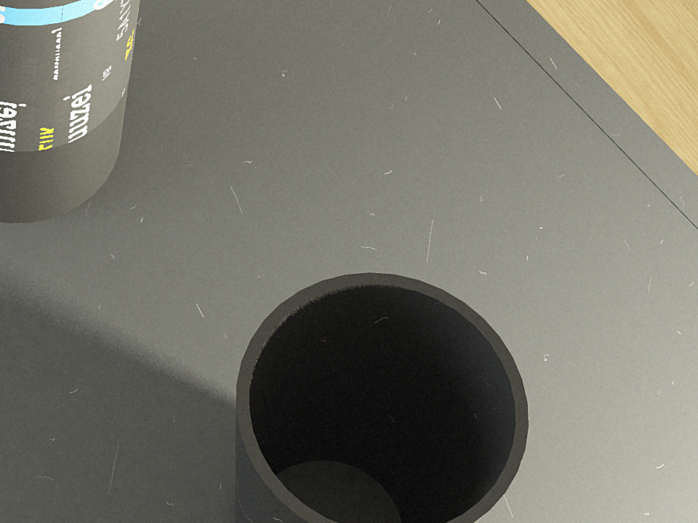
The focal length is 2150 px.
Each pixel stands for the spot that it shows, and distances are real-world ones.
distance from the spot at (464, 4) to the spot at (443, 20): 9 mm
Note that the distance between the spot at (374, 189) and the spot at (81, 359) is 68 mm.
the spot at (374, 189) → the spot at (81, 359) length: 68 mm
